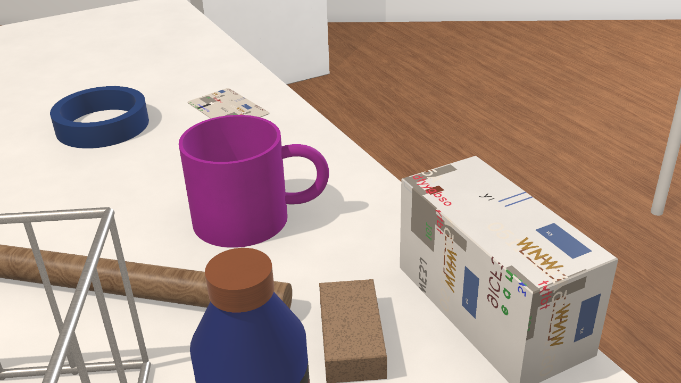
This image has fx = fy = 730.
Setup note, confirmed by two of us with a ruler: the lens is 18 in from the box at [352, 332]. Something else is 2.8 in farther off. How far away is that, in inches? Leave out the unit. 20.8
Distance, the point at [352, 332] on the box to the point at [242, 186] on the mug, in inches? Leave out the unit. 5.8
